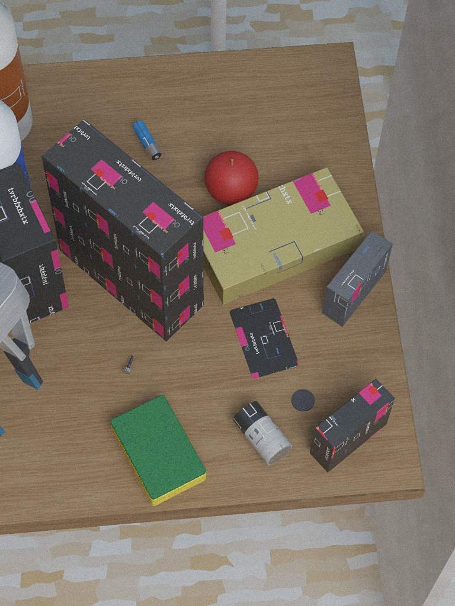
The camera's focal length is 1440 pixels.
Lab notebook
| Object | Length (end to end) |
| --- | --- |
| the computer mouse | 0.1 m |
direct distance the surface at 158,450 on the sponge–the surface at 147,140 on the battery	0.4 m.
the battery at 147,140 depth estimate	1.7 m.
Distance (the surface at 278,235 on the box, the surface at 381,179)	0.4 m.
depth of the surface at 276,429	1.5 m.
